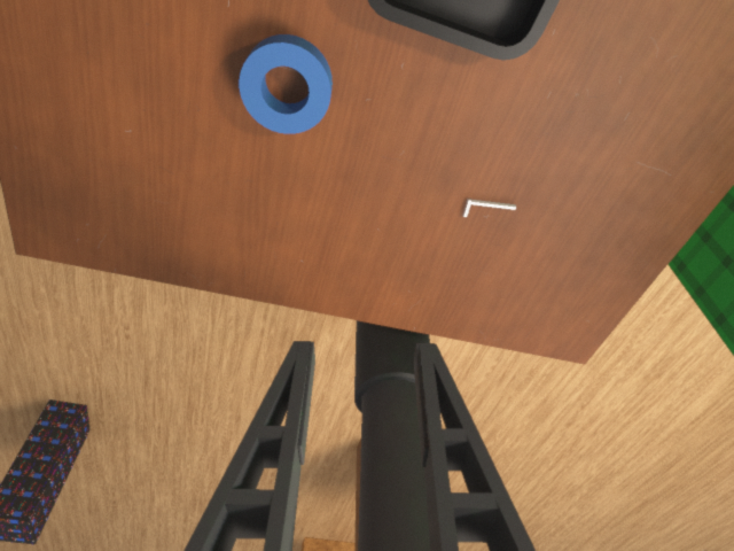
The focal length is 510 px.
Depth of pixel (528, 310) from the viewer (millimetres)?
495 mm

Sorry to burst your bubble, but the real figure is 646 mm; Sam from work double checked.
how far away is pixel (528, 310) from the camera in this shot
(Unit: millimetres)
646 mm

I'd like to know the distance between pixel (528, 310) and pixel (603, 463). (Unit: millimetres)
2657 mm

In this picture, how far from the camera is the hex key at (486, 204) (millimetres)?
541 mm

